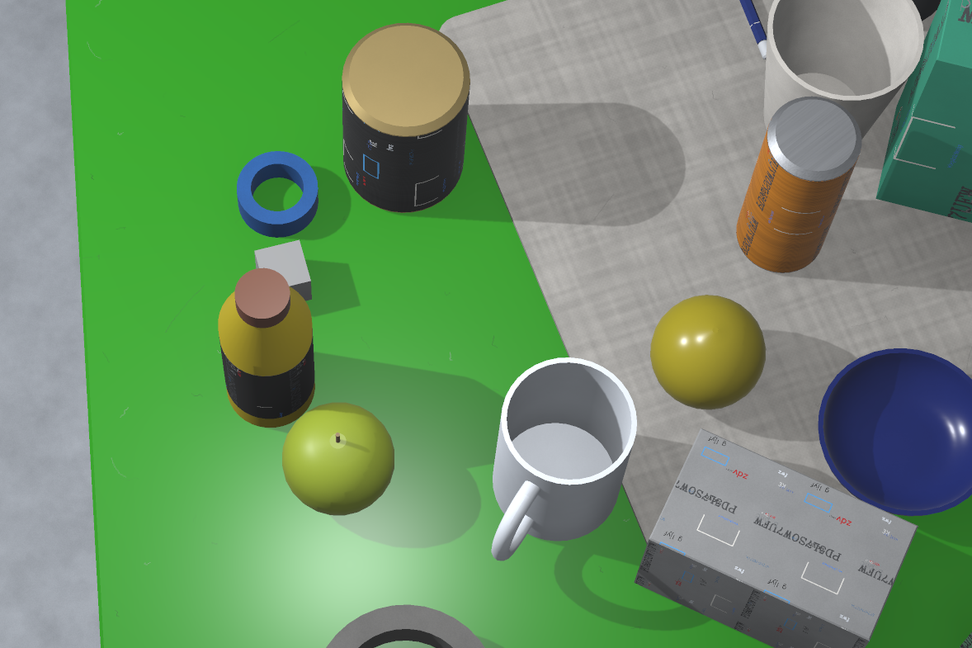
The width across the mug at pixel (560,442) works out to 0.07 m.
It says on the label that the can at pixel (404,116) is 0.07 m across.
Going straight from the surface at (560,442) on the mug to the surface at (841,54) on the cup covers 0.3 m.
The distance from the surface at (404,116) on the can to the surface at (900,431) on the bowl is 0.34 m.
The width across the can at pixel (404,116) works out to 0.07 m.
